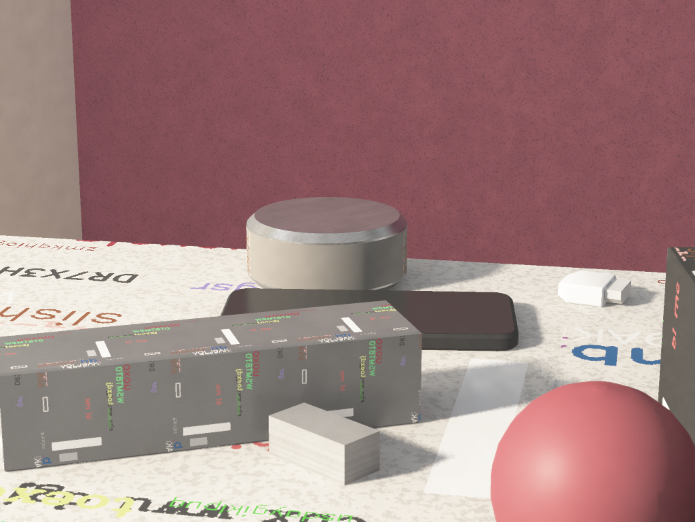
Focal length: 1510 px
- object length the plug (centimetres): 4
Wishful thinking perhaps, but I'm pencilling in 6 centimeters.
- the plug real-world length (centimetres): 4
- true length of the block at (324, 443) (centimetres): 5
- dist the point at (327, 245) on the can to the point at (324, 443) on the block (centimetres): 21
